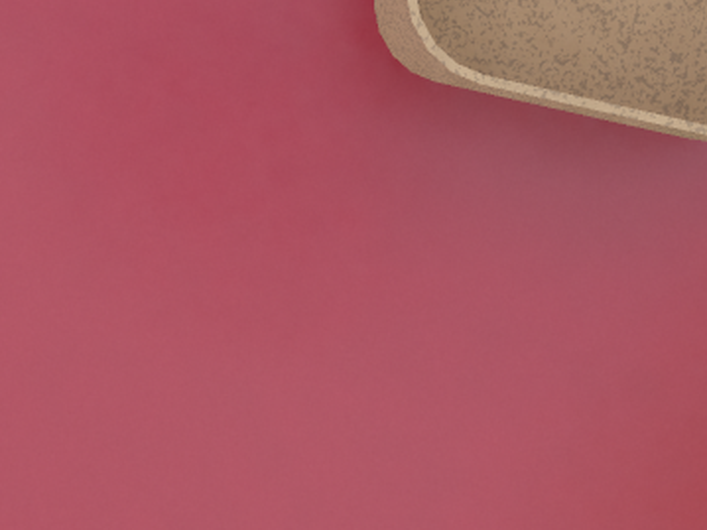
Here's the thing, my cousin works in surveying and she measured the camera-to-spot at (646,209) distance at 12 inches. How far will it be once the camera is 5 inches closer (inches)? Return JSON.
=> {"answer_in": 7}
